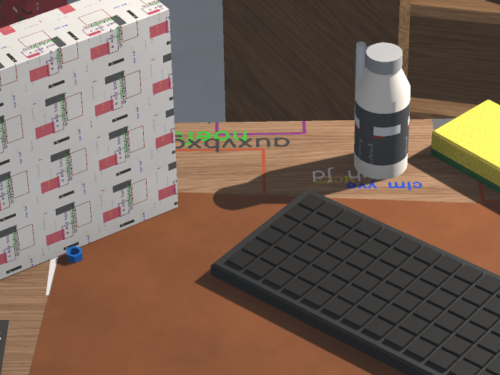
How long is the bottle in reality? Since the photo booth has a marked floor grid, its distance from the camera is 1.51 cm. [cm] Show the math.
1.51 cm can't be right, so I'll go by the picture.
Distance from the camera ≈ 150.8 cm
Edges: (380, 179), (384, 43)
Size in the image = √((384 - 380)² + (179 - 43)²) = 136 px
Focal length ≈ 1770 px
True size = distance from the camera × size in the image / focal length = 150.8 × 136 / 1770 = 11.6 cm
